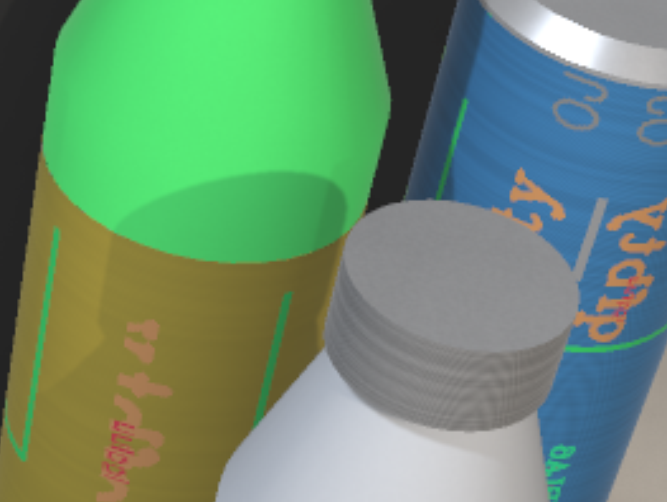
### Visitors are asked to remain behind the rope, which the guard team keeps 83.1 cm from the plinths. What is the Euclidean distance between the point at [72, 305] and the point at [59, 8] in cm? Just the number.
5.3

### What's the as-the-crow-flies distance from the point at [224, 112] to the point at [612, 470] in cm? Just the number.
12.7

